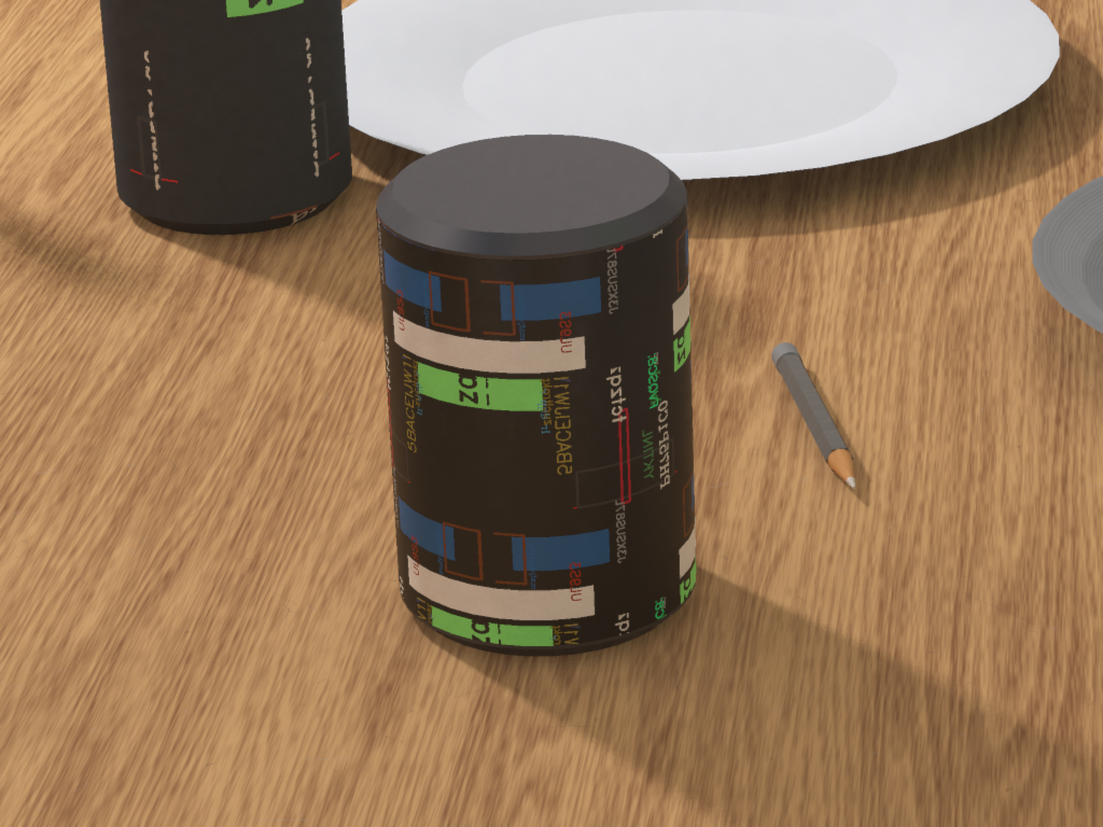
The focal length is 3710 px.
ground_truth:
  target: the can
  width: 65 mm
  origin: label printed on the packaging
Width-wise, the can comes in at 65 mm.
